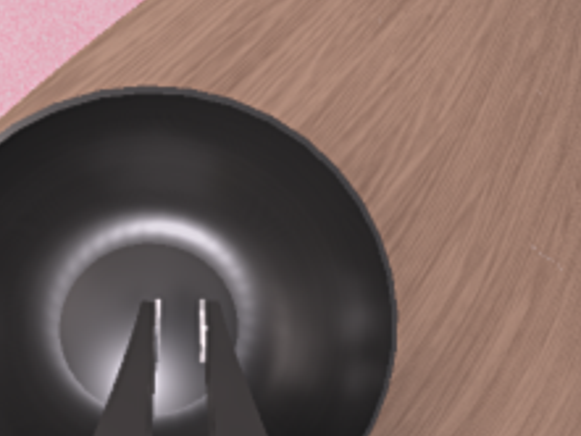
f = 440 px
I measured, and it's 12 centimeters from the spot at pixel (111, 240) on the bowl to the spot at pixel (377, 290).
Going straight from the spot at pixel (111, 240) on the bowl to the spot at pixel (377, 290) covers 12 centimeters.
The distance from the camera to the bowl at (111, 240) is 19 centimeters.
